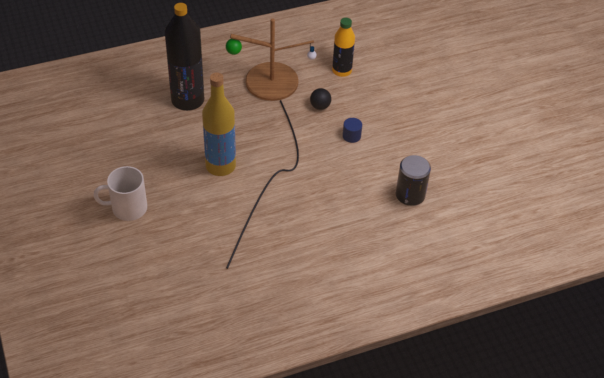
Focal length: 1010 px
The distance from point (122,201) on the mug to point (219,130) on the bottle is 0.9 ft.
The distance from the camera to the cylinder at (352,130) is 8.3 ft.
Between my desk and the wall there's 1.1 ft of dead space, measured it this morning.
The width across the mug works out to 0.4 ft.
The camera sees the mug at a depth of 7.7 ft.
